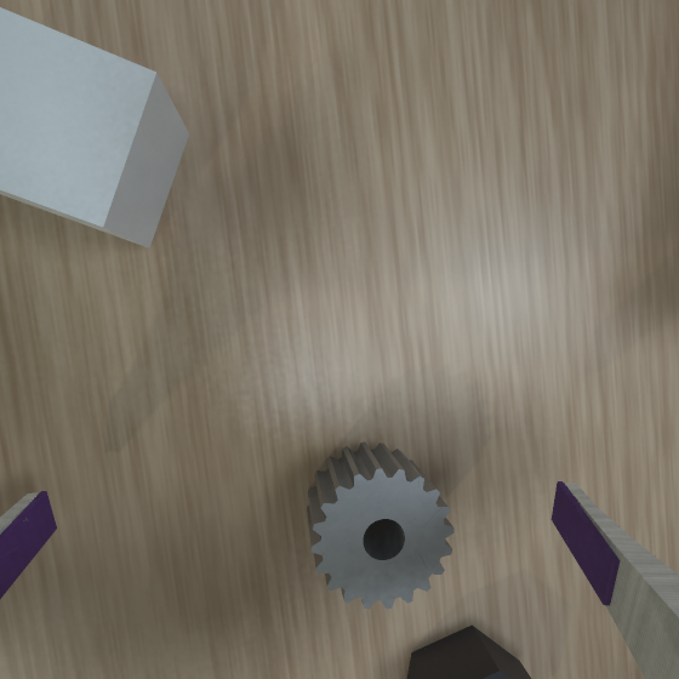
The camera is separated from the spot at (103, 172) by 84 mm.
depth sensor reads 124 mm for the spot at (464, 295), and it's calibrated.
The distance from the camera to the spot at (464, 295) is 124 mm.
